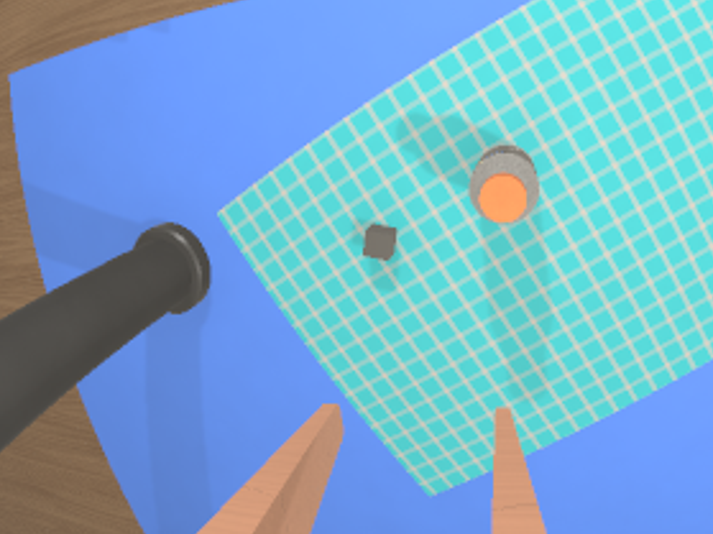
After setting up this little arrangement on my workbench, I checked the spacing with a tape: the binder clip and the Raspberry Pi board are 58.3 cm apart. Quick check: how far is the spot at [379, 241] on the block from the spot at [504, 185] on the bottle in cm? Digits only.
15.1
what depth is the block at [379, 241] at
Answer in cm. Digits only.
45.4
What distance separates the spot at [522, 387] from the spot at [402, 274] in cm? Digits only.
15.5
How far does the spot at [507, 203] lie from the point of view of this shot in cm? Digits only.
32.8
